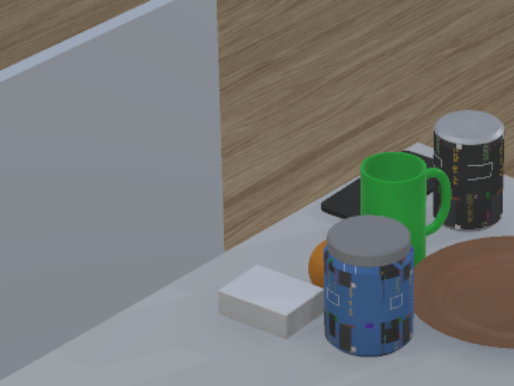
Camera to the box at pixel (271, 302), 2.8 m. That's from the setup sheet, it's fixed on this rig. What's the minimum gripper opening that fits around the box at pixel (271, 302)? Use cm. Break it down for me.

Distance from the camera ≈ 280.0 cm, as given
Opposite edges: (226, 285), (315, 317)
Apparent span = √((315 − 226)² + (317 − 285)²) = 95 px
Focal length ≈ 2810 px
Real span = distance from the camera × apparent span ÷ focal length = 280.0 × 95 ÷ 2810 = 9.5 cm
